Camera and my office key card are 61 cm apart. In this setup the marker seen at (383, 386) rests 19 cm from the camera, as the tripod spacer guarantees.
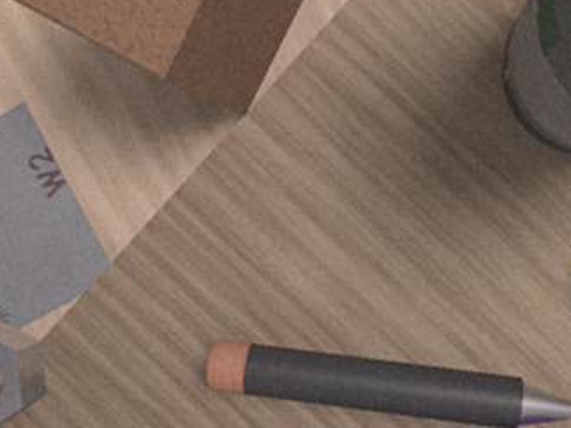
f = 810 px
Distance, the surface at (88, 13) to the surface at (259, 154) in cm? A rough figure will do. 7
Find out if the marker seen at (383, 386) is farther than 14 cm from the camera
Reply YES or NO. YES
